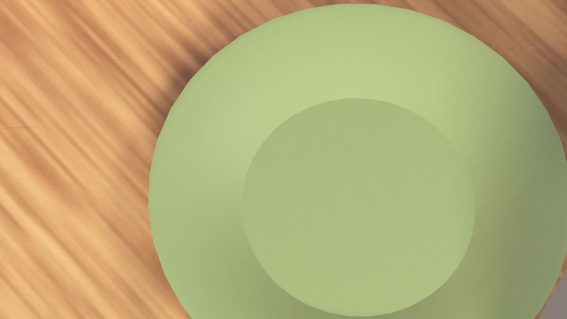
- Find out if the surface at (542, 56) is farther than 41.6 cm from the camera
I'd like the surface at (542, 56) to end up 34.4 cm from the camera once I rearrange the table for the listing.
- Yes.
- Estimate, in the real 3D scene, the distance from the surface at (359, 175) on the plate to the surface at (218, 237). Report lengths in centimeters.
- 6.1 cm.
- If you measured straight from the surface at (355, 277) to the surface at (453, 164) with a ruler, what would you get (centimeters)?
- 6.1 cm.
